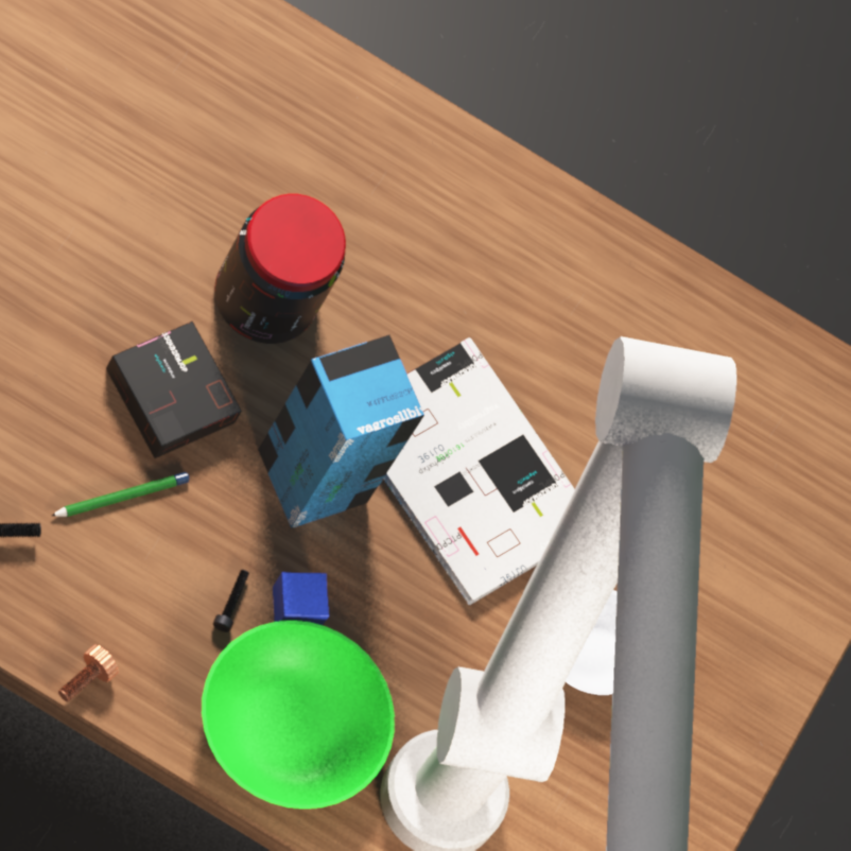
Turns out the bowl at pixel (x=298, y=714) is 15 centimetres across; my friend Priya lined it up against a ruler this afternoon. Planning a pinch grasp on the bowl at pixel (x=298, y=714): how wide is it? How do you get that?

True size = 15.0 cm (your figure)
There's nothing to calculate: the width is 15.0 cm.
